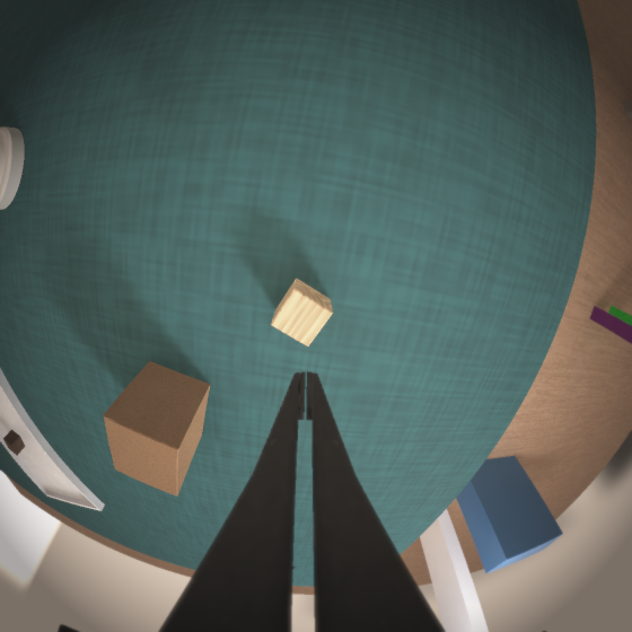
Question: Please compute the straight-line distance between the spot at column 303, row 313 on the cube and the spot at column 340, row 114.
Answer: Around 13.1 cm.

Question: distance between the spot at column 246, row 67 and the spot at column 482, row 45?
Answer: Around 18.4 cm, point to point.

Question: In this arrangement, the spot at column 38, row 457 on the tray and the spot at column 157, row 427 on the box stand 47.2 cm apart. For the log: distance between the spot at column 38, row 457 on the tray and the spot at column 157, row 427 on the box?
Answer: I get 47.2 cm.

